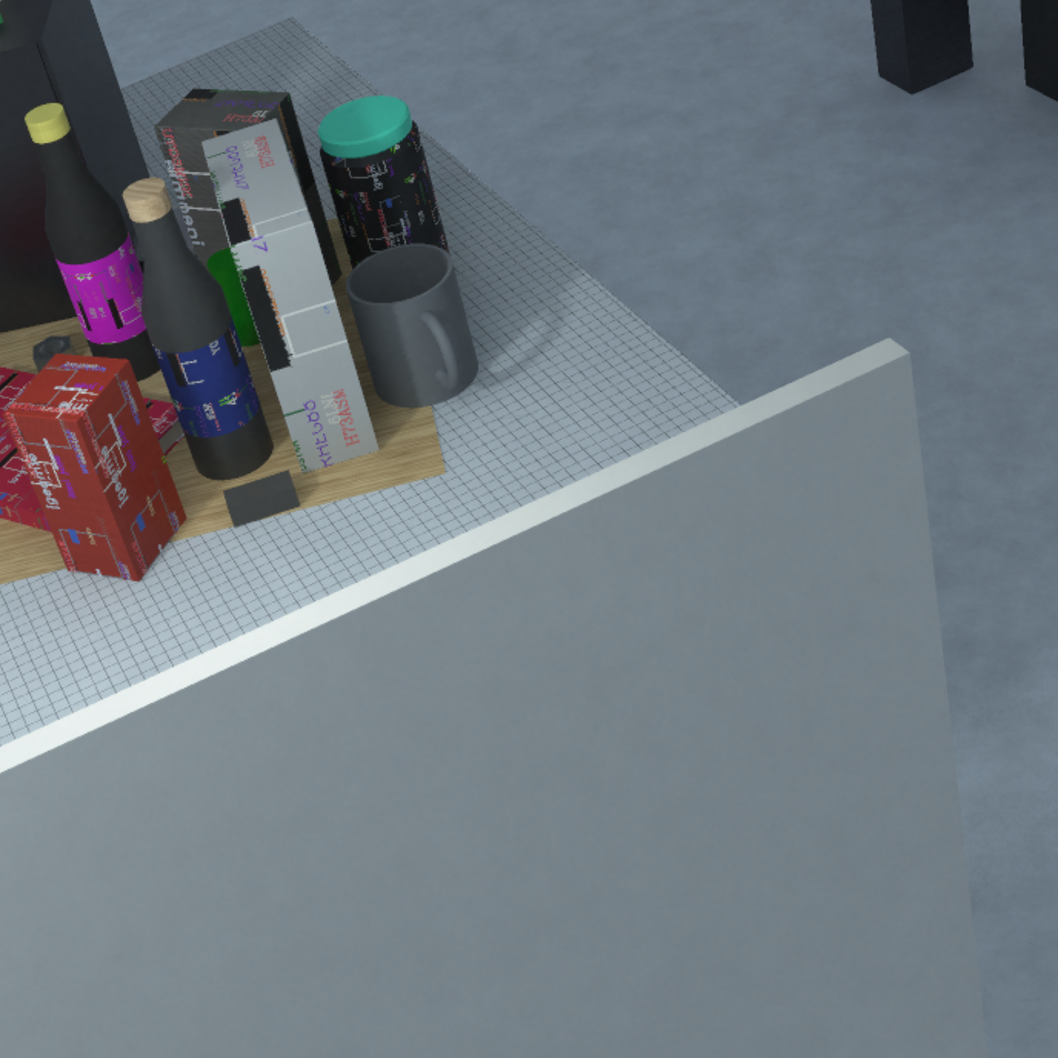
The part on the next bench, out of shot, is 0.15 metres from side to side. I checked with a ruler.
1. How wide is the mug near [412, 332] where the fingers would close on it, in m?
The width of the mug near [412, 332] is 0.08 metres.
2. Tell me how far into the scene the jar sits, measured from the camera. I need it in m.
The camera sees the jar at a depth of 1.6 metres.
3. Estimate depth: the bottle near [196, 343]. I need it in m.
In camera coordinates, the bottle near [196, 343] has a depth of 1.48 metres.
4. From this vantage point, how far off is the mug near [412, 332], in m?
In camera coordinates, the mug near [412, 332] has a depth of 1.51 metres.
